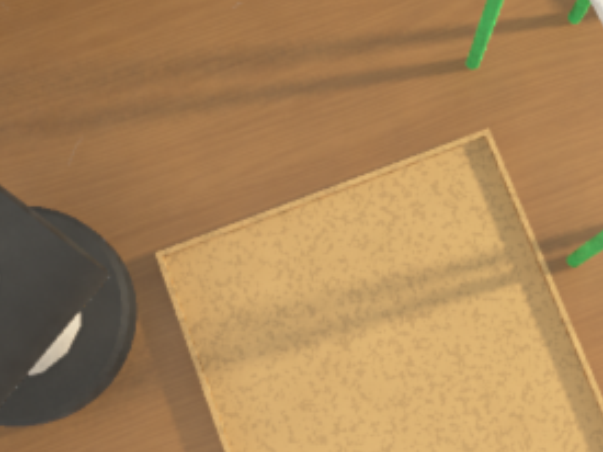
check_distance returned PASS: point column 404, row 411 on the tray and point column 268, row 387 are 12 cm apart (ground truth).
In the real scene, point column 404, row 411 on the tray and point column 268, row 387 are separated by 12 cm, point to point.
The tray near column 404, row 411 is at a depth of 94 cm.
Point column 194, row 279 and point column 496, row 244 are 27 cm apart.
